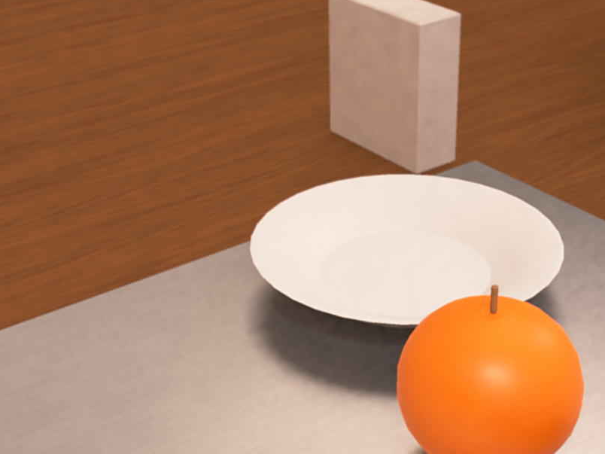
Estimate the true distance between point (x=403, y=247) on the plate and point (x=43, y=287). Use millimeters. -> 1889
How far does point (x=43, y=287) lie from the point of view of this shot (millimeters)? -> 2365
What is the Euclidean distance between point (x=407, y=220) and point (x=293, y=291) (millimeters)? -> 102
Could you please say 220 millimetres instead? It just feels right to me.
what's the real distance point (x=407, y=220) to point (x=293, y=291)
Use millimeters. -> 102
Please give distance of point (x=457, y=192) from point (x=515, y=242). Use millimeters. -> 48
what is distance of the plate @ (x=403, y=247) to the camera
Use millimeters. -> 565
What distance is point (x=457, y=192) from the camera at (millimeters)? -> 587
